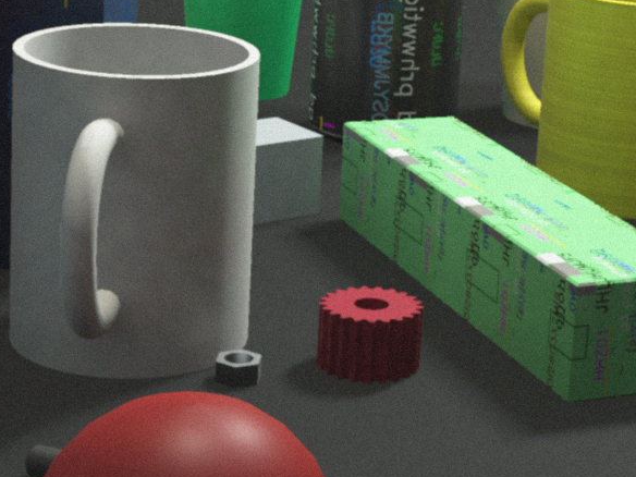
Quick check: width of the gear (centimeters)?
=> 3.2 centimeters
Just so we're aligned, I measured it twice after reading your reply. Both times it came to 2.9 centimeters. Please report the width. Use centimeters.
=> 2.9 centimeters
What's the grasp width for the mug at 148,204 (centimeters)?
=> 6.6 centimeters
